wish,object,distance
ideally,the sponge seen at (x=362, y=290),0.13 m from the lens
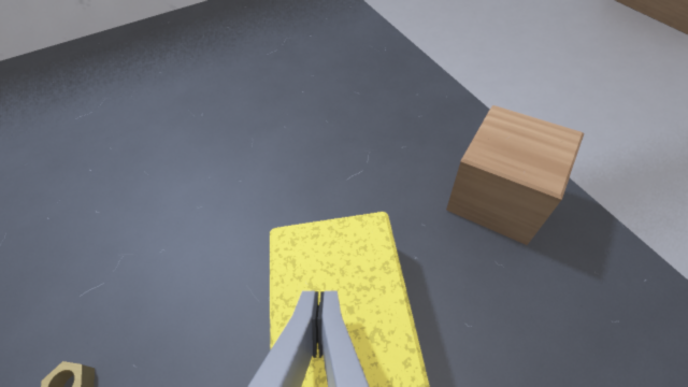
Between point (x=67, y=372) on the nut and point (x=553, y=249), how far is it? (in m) 0.27
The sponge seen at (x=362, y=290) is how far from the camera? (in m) 0.16
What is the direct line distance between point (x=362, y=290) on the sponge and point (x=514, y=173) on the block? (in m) 0.1
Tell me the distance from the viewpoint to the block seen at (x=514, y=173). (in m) 0.18
